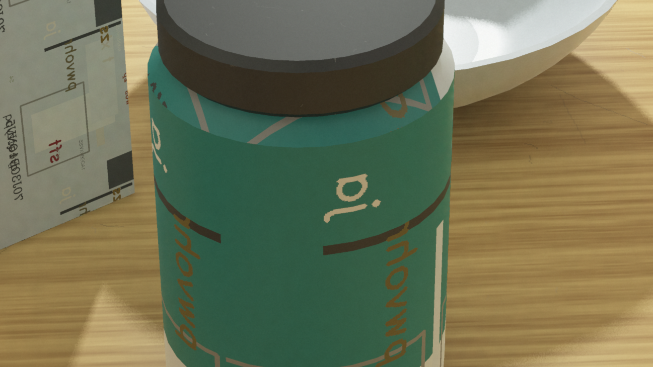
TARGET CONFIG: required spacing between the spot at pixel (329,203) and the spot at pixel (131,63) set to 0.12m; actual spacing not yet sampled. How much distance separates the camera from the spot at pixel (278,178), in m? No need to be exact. 0.46
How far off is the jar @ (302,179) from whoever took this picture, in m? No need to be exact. 0.46
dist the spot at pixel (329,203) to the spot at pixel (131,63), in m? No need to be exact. 0.23
